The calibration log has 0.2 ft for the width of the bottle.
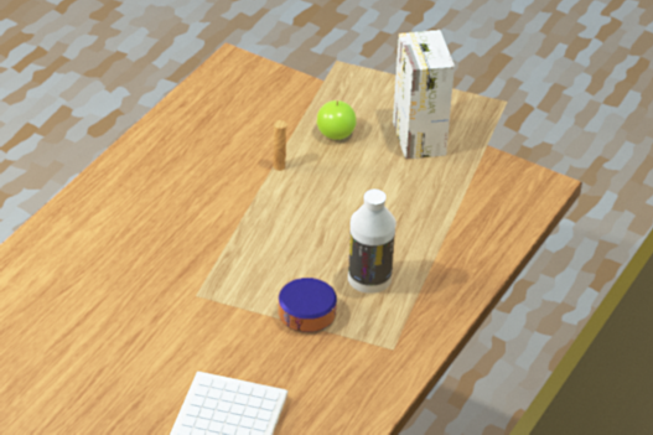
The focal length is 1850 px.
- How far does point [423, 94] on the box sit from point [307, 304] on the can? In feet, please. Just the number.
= 1.3
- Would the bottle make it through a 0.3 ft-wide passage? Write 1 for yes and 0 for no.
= 1
